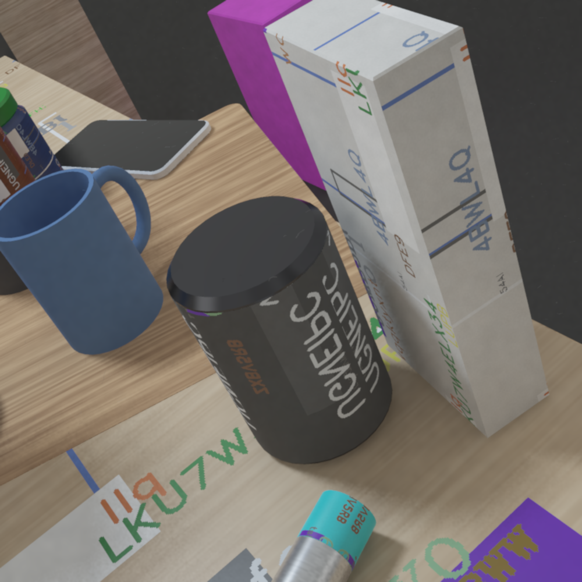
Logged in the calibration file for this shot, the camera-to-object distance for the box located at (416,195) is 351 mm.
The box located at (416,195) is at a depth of 351 mm.
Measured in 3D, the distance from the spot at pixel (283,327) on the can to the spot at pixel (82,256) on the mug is 234 mm.
